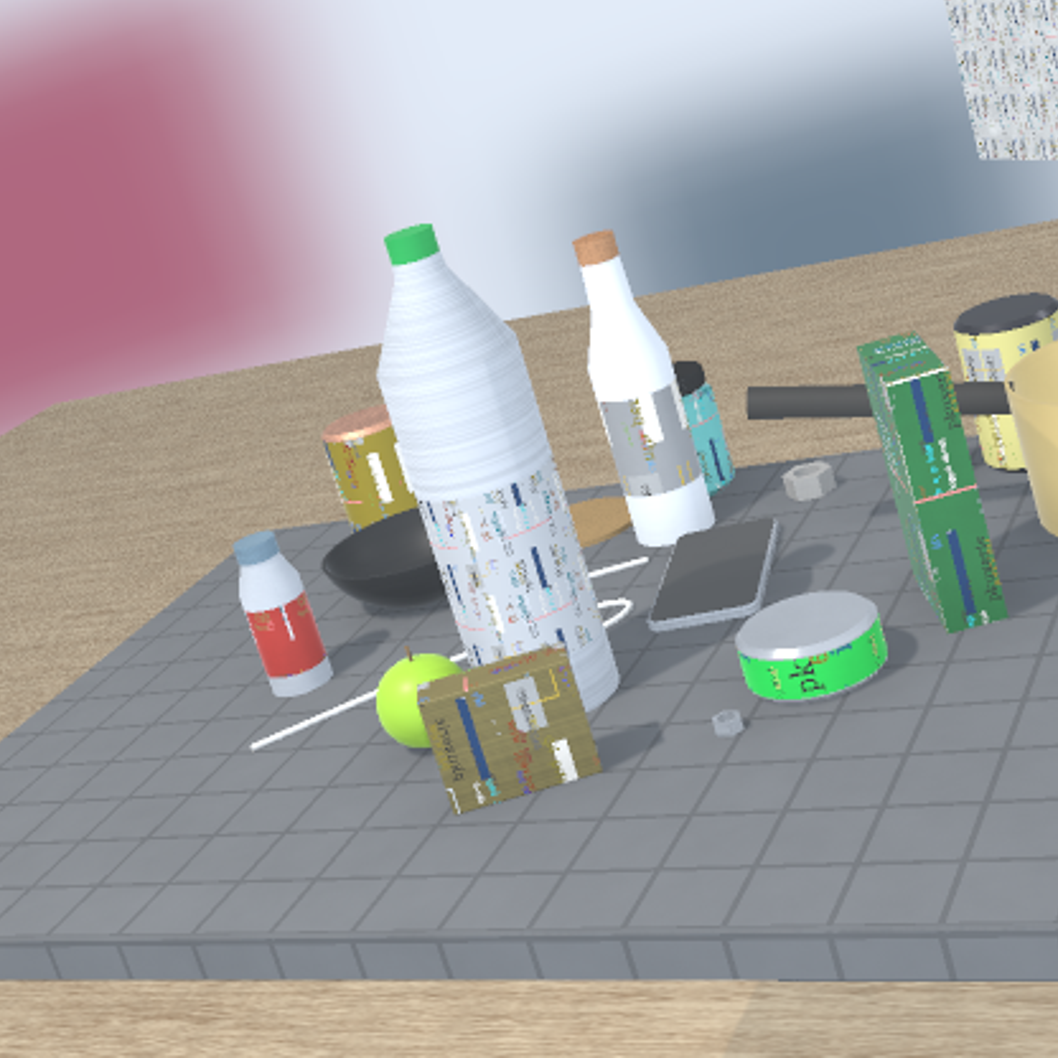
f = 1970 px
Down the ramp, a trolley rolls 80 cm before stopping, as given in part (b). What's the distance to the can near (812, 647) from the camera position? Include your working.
Actual span ≈ 8.2 cm
Endpoints: (743, 664), (882, 630)
Apparent span = √((882 - 743)² + (664 - 630)²) = 143 px
Depth = focal length · actual span / apparent span = 1970 · 8.2 / 143 = 113.0 cm
